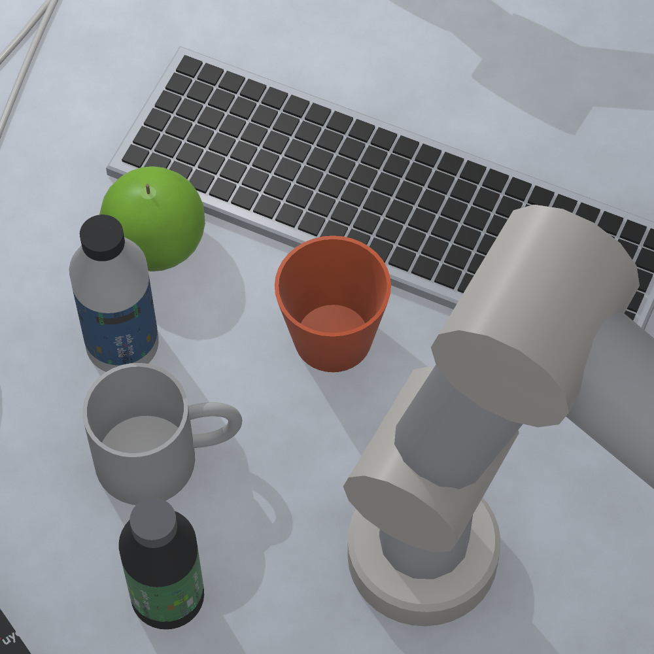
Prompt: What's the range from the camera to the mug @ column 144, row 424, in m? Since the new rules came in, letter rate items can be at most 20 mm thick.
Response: Approximately 1.52 metres.

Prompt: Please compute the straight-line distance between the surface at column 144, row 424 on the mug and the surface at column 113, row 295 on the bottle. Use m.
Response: Somewhere around 0.12 metres.

